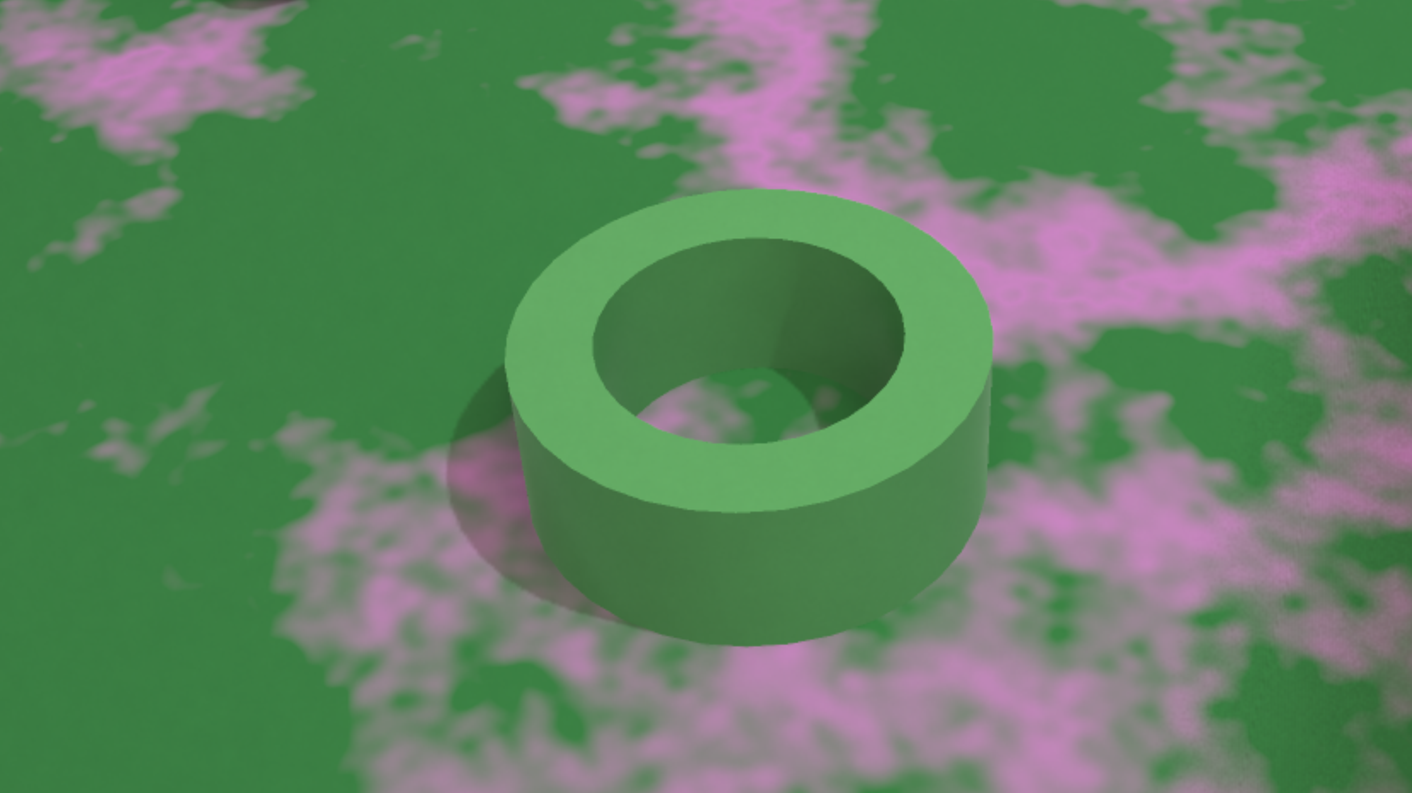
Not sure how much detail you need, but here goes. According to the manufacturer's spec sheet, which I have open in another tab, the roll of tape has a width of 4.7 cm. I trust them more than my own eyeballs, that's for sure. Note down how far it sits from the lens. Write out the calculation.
Actual span ≈ 4.7 cm, as given
Opposite edges: (514, 417), (988, 417)
Span in pixels = 988 − 514 = 474 px
Focal length ≈ 1890 px
Depth = focal length × actual span / span in pixels = 1890 × 4.7 / 474 = 18.7 cm
